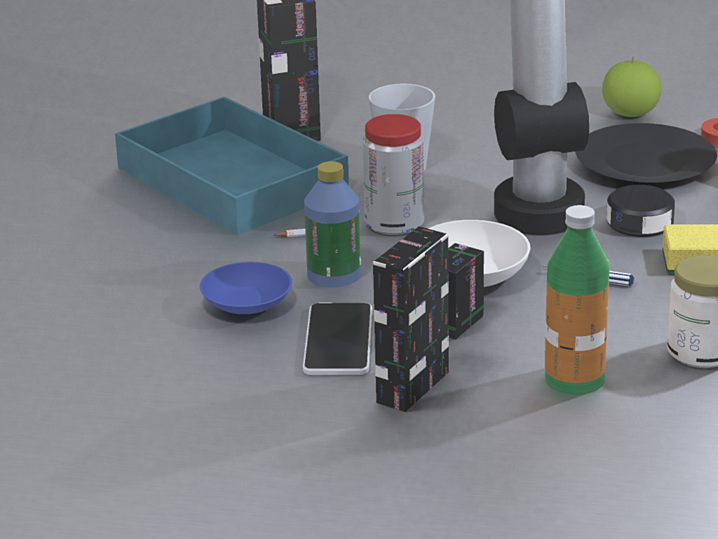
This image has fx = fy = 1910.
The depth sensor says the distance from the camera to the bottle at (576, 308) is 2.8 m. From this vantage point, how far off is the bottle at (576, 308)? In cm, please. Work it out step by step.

Depth = 280.0 cm (from the question)
There's nothing to calculate: the depth is 280.0 cm.
